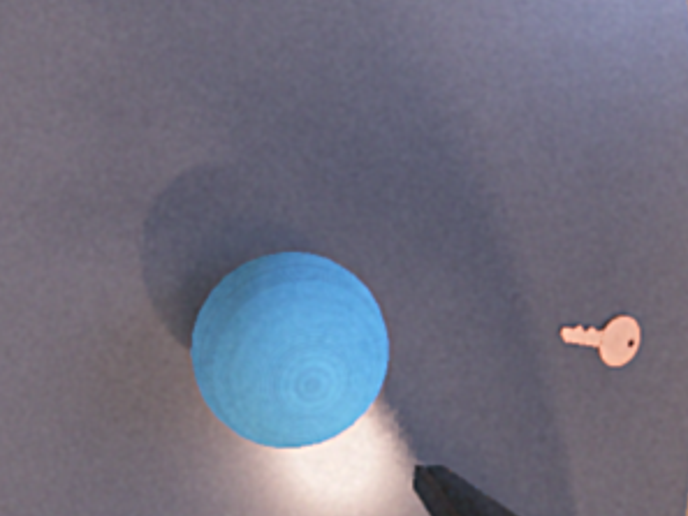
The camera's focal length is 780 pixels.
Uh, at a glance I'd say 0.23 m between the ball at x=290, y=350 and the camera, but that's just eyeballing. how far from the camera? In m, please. 0.229 m.
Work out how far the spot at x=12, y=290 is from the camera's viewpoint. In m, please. 0.263 m.
